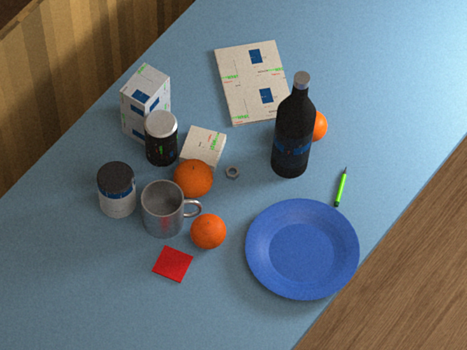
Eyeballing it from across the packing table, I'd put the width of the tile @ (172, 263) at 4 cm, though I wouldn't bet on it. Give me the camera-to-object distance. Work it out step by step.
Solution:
Real size ≈ 6.2 cm
Edges: (158, 258), (186, 269)
Size in pixels = √((186 − 158)² + (269 − 258)²) = 30 px
Focal length ≈ 1160 px
Depth = focal length × real size / size in pixels = 1160 × 6.2 / 30 = 239.7 cm
